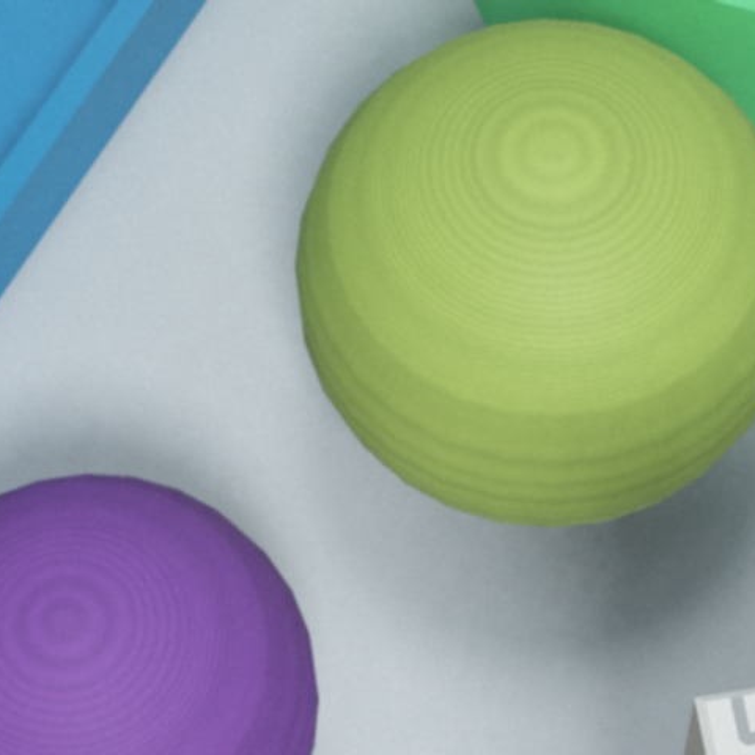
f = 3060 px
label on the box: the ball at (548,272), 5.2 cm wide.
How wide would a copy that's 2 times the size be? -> 10.4 cm.
